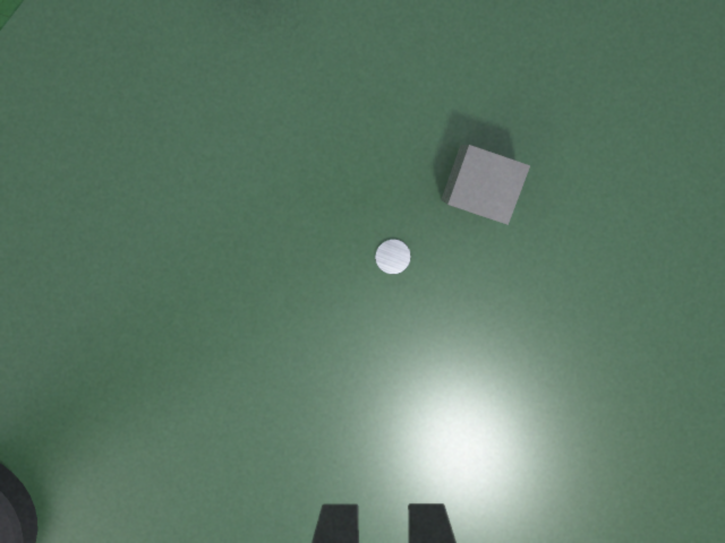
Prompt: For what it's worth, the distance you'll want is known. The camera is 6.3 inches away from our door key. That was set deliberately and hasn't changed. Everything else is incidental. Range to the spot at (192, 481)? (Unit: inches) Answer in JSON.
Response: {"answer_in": 15.2}

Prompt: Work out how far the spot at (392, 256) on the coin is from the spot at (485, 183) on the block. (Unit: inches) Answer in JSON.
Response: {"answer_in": 2.6}

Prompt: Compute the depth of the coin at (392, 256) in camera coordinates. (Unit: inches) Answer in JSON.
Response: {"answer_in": 14.2}

